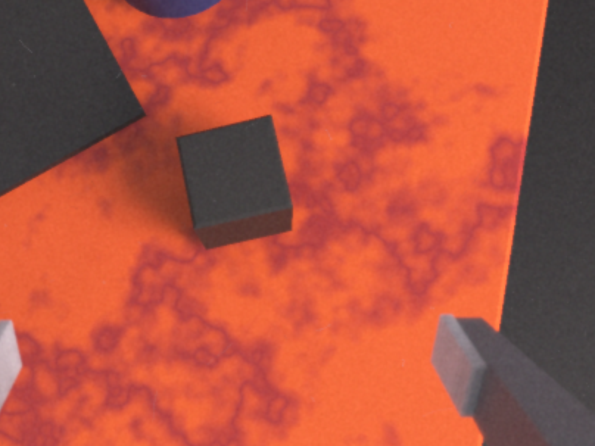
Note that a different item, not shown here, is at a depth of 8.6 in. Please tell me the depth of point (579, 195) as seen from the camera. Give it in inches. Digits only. 45.5
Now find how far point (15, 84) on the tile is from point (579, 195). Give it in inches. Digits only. 44.1
